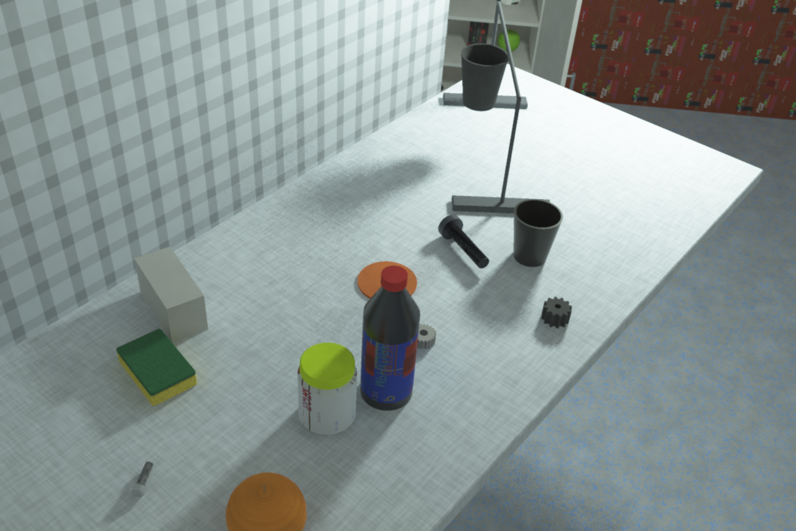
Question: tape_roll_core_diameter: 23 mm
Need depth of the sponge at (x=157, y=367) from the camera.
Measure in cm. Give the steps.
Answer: Actual size ≈ 6.6 cm
Edges: (135, 382), (178, 350)
Size in the image = √((178 − 135)² + (382 − 350)²) = 54 px
Focal length ≈ 870 px
Distance = focal length × actual size / size in the image = 870 × 6.6 / 54 = 106.3 cm
